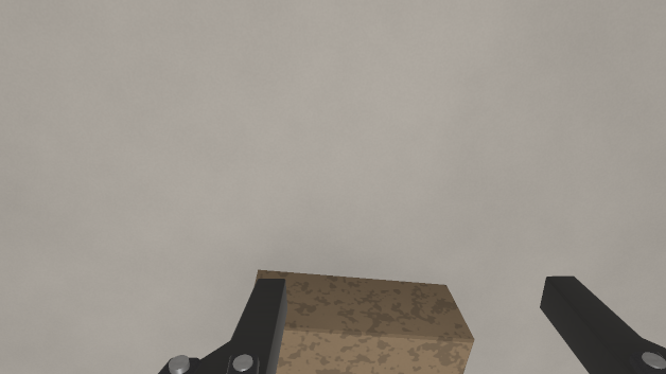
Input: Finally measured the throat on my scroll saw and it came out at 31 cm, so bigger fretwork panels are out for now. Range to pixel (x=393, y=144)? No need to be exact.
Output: It's 14 cm away.
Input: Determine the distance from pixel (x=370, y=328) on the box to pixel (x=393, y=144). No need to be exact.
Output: Just about 7 cm.
